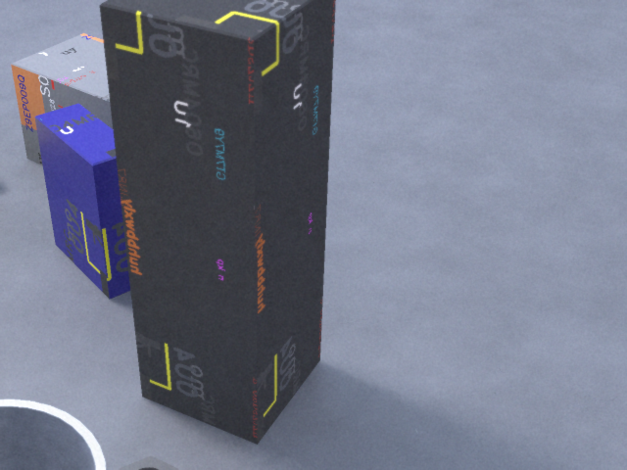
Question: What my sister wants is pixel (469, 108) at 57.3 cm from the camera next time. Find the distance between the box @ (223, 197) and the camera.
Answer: 35.7 cm

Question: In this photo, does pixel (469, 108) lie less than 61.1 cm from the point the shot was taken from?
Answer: No

